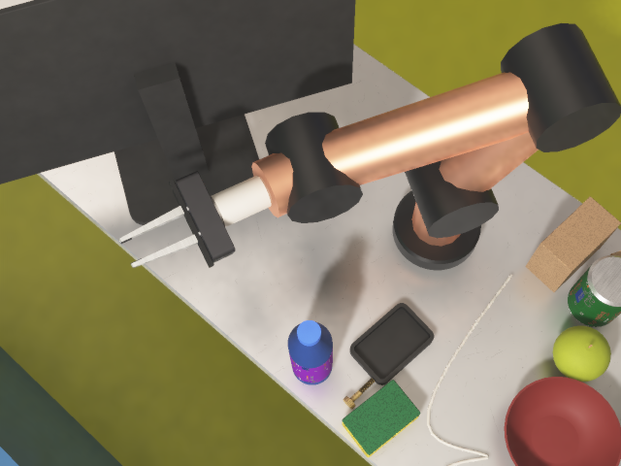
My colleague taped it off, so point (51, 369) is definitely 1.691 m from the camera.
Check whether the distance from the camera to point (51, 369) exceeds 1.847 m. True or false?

False.

